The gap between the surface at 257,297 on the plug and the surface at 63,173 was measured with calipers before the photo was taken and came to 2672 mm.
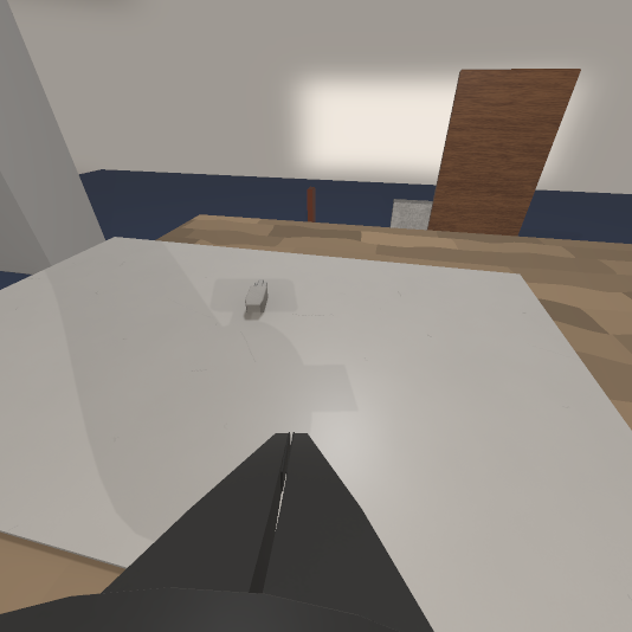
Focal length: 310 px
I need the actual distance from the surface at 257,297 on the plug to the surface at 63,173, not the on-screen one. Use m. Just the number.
2.672
